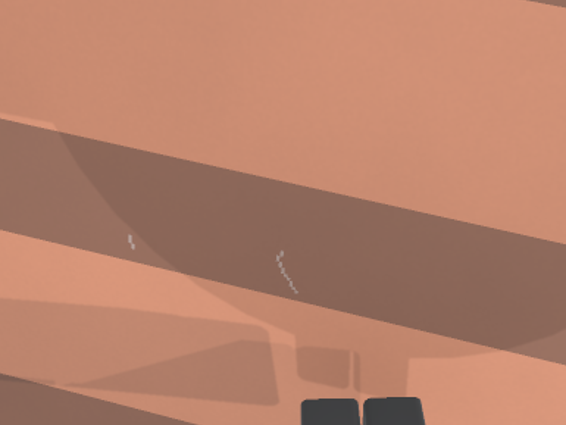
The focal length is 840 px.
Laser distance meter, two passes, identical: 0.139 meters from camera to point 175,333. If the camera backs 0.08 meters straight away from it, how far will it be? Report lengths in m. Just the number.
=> 0.219
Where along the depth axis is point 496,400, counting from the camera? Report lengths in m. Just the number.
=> 0.129
